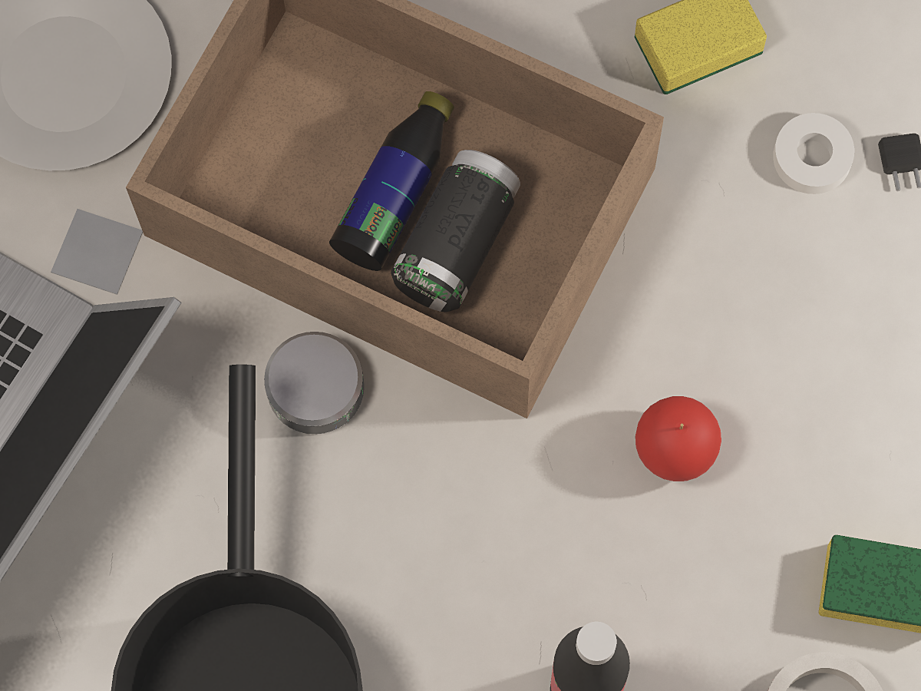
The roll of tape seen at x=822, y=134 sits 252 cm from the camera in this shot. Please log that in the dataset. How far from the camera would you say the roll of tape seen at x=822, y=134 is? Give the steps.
Depth ≈ 252.0 cm (from the question)
No estimate is needed, so the answer is 252.0 cm.
